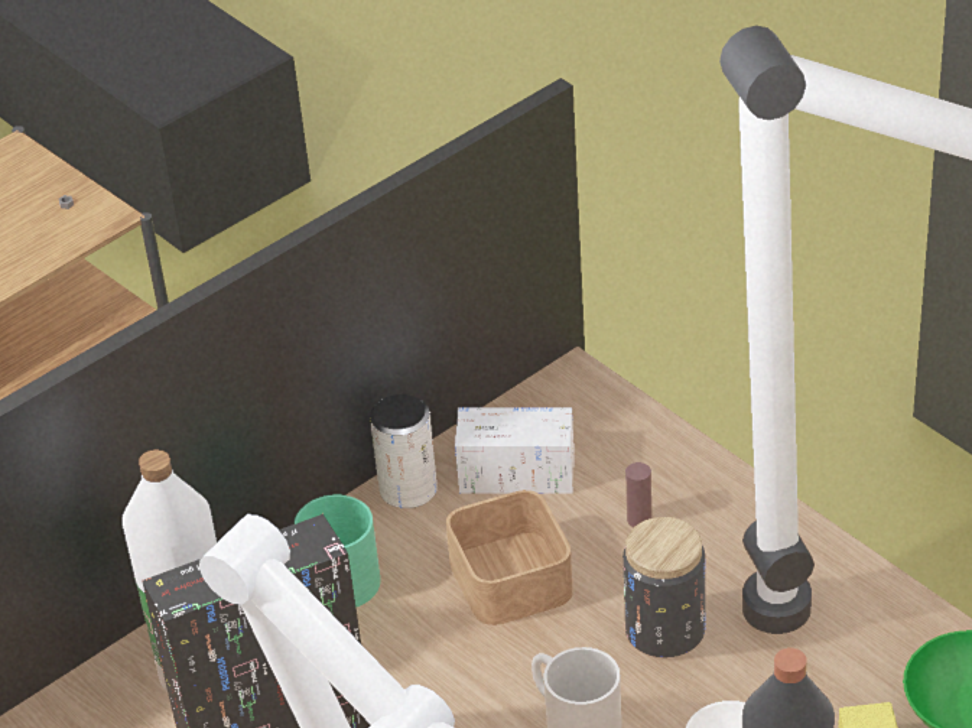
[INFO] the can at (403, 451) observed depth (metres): 2.94
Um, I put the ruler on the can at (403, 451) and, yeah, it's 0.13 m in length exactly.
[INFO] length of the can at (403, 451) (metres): 0.13
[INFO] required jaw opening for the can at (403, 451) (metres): 0.06
